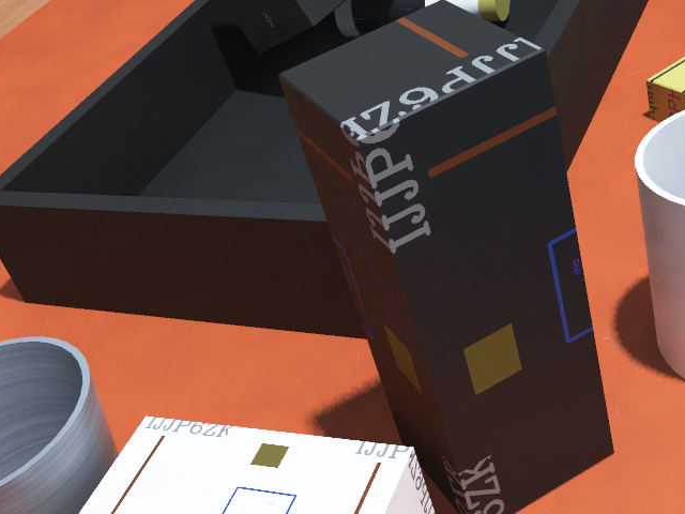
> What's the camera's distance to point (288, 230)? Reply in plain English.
Measured from the camera, point (288, 230) is 51.2 centimetres away.
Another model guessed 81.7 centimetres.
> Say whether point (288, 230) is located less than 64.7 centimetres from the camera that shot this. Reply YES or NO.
YES.
